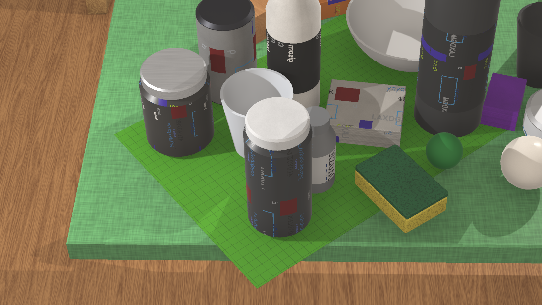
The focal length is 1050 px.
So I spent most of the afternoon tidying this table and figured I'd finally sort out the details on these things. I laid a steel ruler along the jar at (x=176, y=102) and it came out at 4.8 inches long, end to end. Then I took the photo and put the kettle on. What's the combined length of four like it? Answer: 19.2 inches.
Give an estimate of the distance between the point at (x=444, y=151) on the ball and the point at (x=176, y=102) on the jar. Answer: ~11.5 inches.
